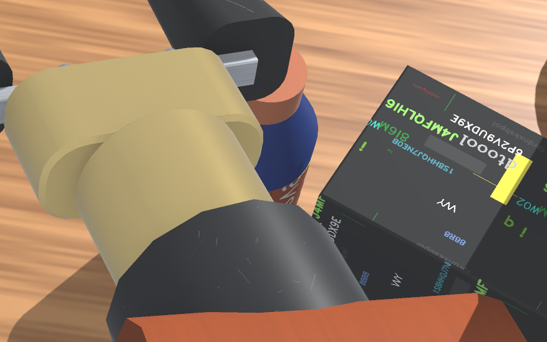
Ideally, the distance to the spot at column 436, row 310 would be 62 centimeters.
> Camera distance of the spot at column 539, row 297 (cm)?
around 72.5 centimeters
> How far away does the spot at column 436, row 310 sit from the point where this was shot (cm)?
around 59.7 centimeters
